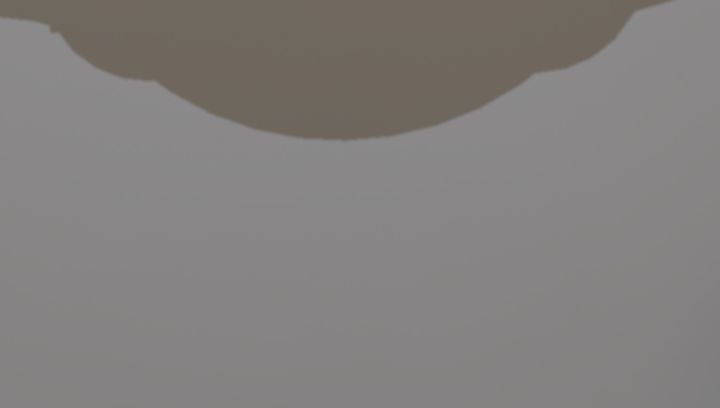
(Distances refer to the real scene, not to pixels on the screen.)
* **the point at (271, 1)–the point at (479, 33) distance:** 0.033 meters
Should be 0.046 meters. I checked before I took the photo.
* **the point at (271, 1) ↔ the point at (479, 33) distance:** 0.046 meters
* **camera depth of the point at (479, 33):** 0.284 meters
